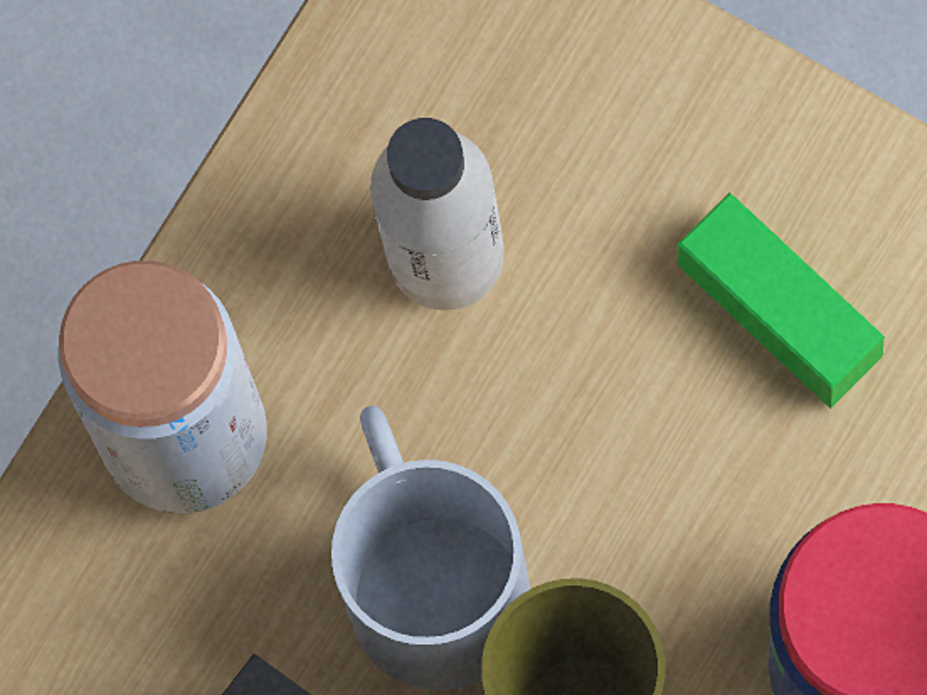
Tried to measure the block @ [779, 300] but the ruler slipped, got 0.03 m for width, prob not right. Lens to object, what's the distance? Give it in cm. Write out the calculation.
Real size ~ 3.8 cm
Edge pixels: (749, 332), (810, 267)
Size in pixels = sqrt((810 - 749)**2 + (332 - 267)**2) = 89 px
Focal length ~ 4950 px
Distance from the camera = focal length * real size / size in pixels = 4950 * 3.8 / 89 = 211.3 cm
